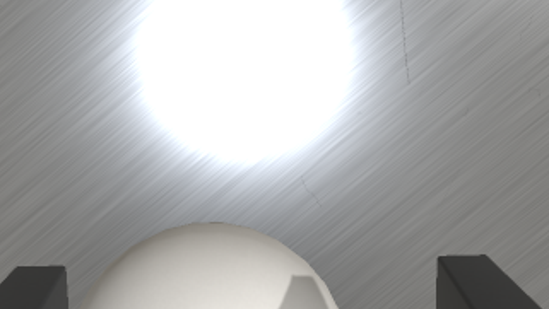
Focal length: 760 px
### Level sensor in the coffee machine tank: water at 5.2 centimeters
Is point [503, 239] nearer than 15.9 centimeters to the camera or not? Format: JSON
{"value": false}

